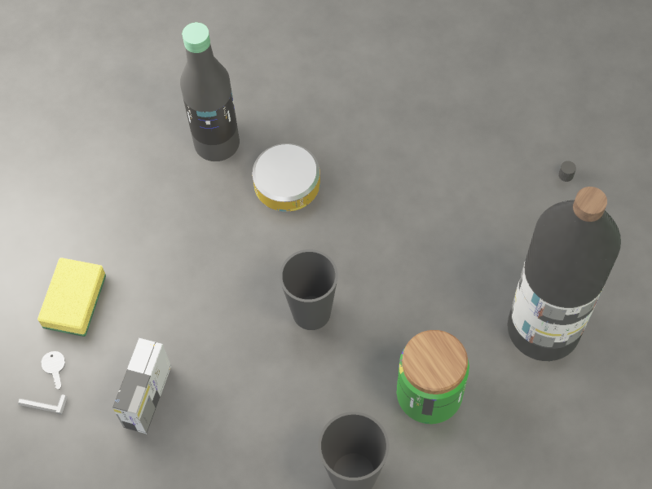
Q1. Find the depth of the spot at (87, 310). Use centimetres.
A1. 139

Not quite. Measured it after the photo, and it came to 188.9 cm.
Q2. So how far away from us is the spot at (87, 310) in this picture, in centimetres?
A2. 188.9

